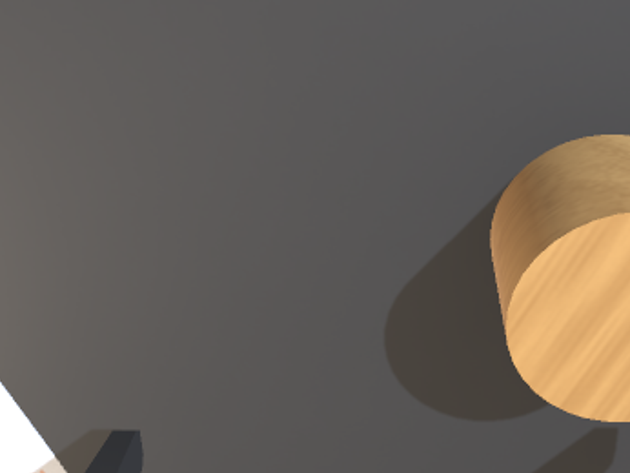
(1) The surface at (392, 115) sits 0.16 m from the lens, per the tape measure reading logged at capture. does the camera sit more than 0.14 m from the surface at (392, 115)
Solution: Yes
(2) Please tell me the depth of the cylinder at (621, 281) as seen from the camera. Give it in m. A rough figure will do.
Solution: 0.14
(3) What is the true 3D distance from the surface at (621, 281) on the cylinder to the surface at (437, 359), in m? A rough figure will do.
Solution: 0.05
